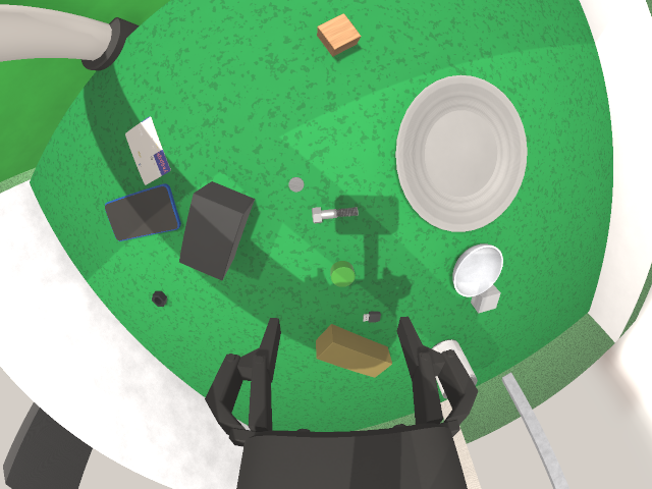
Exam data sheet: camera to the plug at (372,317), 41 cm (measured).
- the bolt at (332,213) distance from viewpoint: 32 cm
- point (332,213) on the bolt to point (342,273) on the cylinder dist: 9 cm
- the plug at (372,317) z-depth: 41 cm
